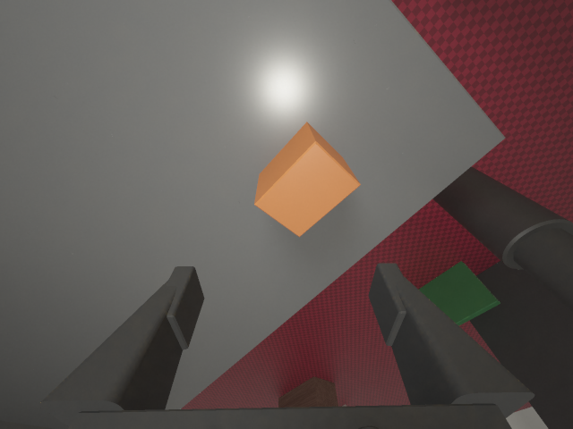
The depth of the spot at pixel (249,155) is 10.3 inches.
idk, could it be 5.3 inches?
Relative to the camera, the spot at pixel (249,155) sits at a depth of 10.3 inches.
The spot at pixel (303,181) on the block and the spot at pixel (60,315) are 19.4 inches apart.
